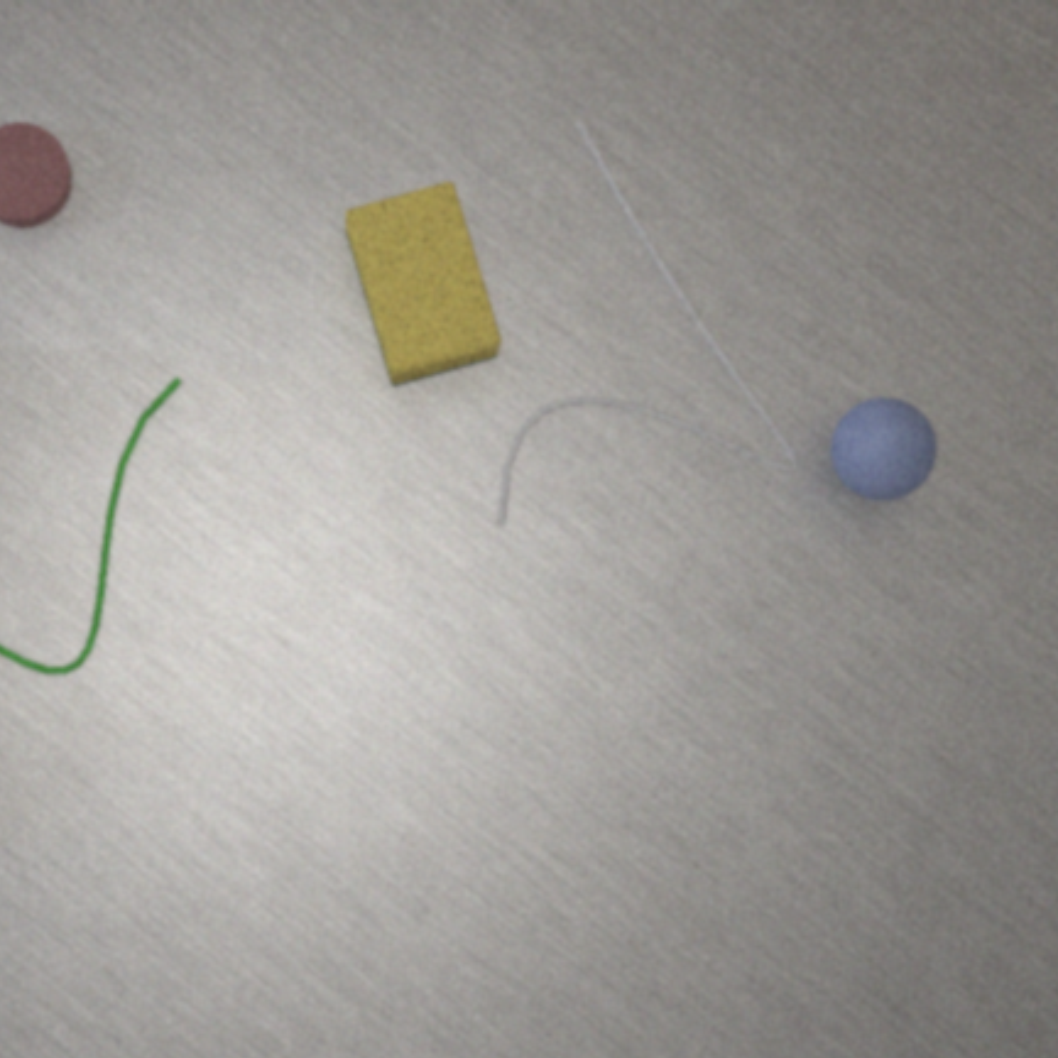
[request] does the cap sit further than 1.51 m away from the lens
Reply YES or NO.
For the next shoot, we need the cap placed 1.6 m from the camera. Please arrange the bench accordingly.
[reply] NO.
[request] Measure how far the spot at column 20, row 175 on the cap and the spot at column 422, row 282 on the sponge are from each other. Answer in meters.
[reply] 0.23
